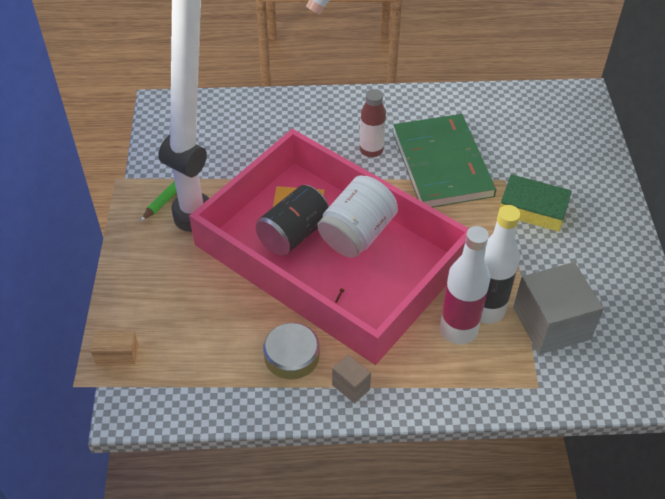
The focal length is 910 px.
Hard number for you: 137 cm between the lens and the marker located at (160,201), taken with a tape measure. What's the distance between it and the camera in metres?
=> 1.37m.
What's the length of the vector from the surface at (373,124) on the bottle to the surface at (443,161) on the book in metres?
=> 0.13m.
